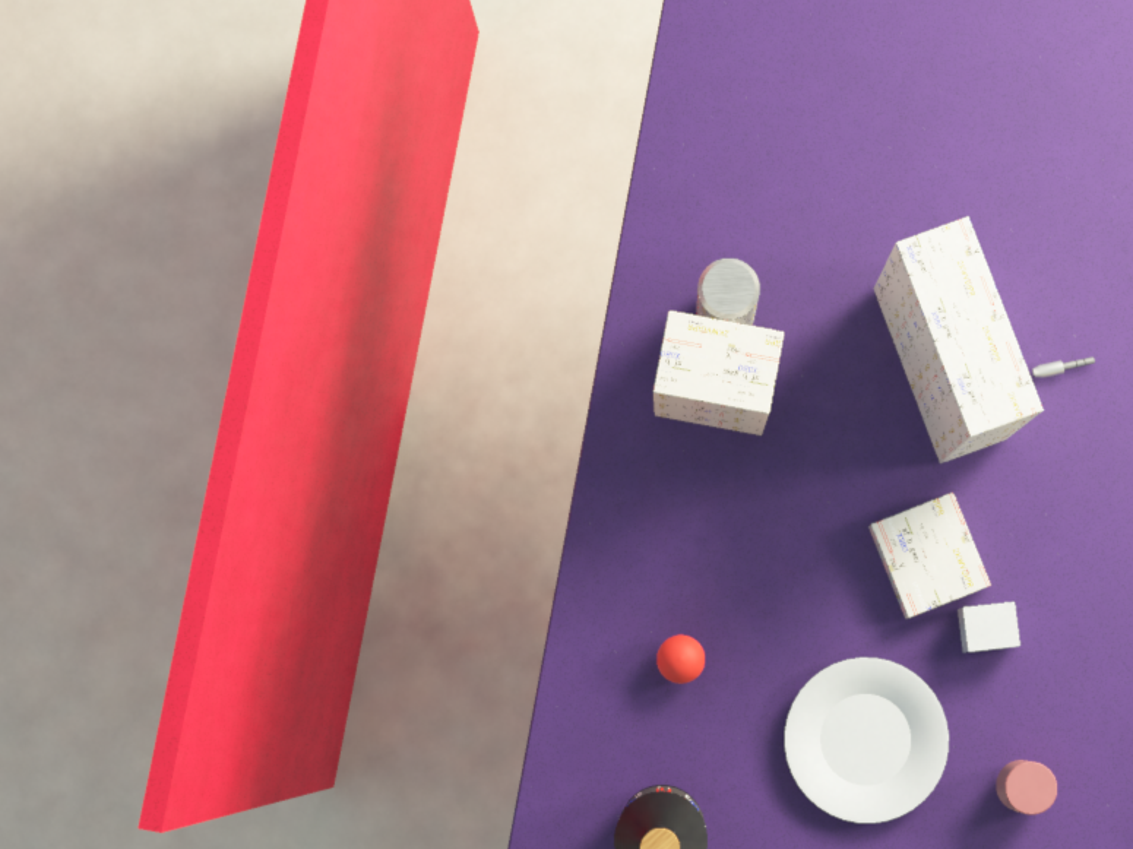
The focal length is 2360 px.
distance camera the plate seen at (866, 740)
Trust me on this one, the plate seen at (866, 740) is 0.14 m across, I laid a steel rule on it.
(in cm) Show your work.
Physical size ~ 14.0 cm (given)
Opposite edges: (785, 740), (948, 740)
Size in the image = 948 - 785 = 163 px
Depth = focal length * physical size / size in the image = 2360 * 14.0 / 163 = 202.7 cm
